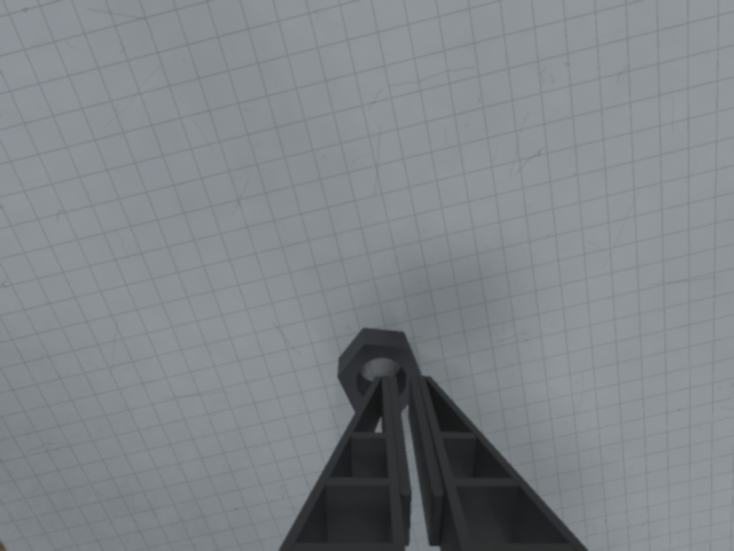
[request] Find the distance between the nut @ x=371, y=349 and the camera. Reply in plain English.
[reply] 4.9 inches or so.
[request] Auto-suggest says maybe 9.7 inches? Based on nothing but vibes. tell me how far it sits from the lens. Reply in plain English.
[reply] Somewhere near 4.9 inches.
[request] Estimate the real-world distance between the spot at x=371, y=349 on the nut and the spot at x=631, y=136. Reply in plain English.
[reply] ~4.2 inches
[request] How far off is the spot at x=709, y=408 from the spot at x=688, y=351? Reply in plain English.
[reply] Somewhere around 1.1 inches.
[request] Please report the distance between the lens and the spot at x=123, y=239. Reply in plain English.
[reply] 4.9 inches from the camera.
